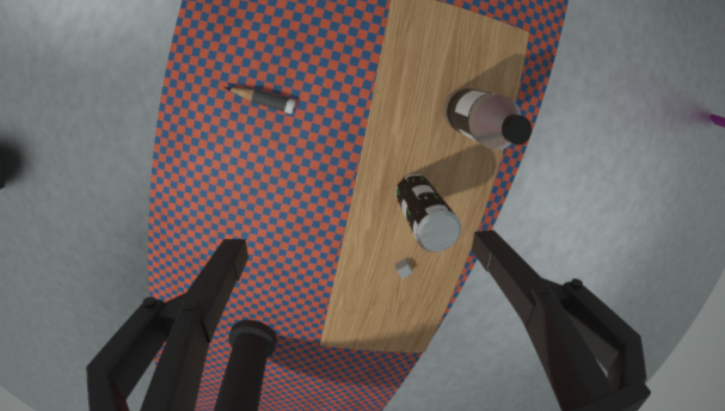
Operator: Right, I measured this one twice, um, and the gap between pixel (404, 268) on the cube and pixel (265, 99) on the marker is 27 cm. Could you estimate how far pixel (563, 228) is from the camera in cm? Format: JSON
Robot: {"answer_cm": 130.4}
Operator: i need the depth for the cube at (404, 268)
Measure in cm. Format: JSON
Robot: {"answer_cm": 43.1}
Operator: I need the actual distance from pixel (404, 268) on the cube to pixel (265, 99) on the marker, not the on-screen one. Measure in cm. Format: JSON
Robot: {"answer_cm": 27}
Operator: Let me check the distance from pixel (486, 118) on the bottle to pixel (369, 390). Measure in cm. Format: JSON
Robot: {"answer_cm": 52.1}
